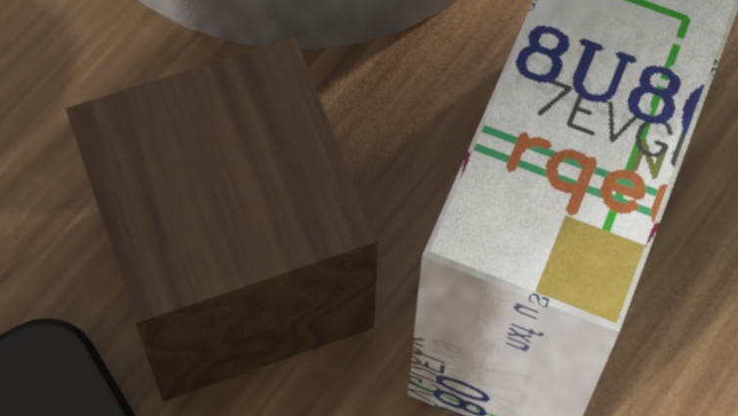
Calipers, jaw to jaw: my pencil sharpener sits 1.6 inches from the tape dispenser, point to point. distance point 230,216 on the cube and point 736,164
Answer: 4.2 inches.
